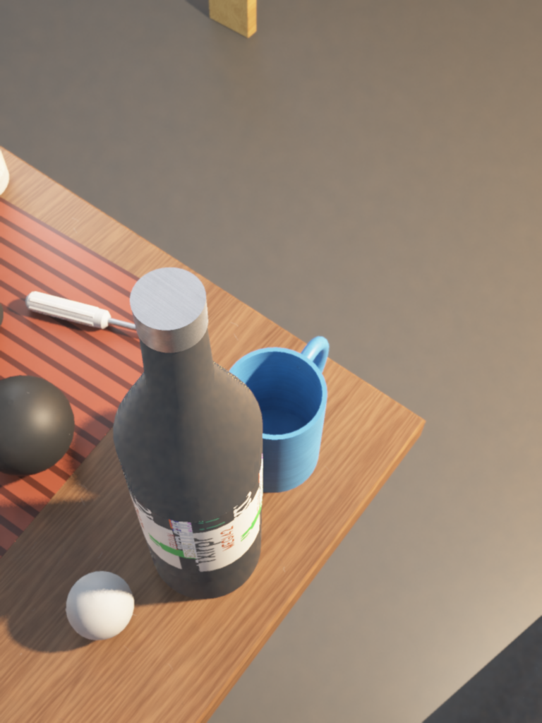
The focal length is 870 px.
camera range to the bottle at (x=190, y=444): 40.3 centimeters
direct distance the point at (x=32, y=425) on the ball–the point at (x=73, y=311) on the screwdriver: 13.3 centimeters
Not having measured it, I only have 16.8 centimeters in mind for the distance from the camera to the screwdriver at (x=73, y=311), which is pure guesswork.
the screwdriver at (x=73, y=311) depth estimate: 68 centimeters
